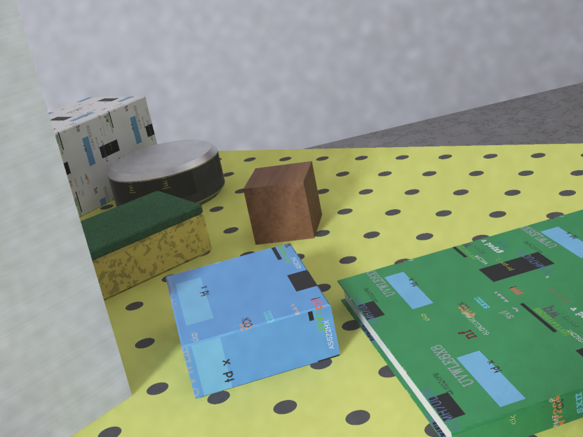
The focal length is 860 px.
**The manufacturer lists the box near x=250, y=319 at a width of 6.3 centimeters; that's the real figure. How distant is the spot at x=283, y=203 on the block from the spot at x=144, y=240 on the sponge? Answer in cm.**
Around 8.1 centimeters.

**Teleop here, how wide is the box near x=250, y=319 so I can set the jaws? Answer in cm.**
6.3 centimeters.

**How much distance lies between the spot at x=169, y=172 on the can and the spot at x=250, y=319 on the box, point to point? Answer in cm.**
Around 23 centimeters.

